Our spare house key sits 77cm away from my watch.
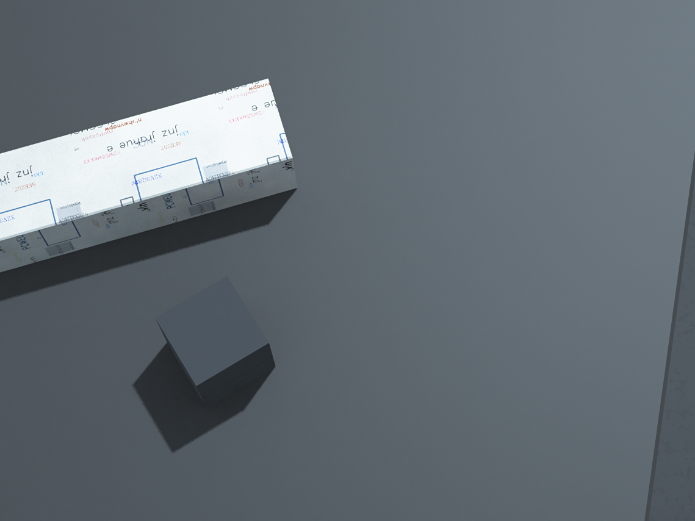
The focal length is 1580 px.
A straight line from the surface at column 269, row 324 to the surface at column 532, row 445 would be 13cm long.
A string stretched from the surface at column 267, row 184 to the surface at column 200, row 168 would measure 4cm.
